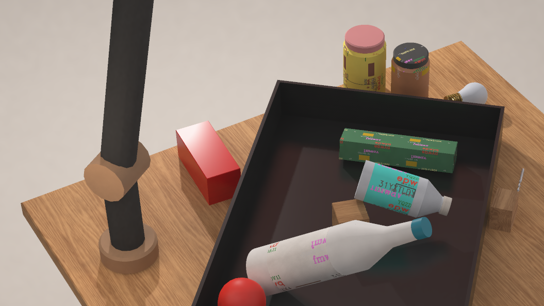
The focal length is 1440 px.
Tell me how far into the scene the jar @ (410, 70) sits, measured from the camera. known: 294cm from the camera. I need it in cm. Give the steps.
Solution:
Depth ≈ 294.0 cm (your figure)
No estimate is needed, so the answer is 294.0 cm.
